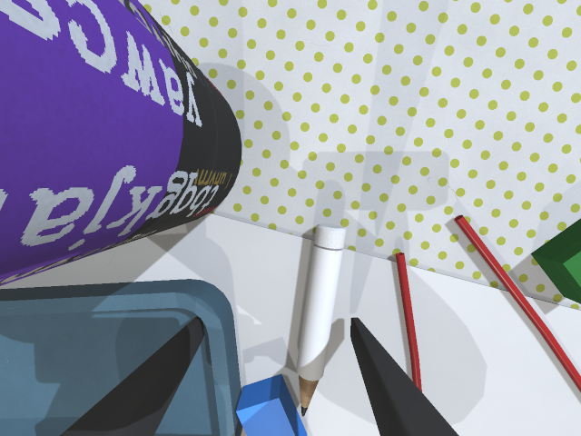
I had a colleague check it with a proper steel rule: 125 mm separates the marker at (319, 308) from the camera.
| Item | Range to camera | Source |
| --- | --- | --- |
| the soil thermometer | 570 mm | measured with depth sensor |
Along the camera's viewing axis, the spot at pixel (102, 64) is 38 mm out.
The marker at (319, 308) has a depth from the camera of 125 mm.
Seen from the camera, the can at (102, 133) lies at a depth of 40 mm.
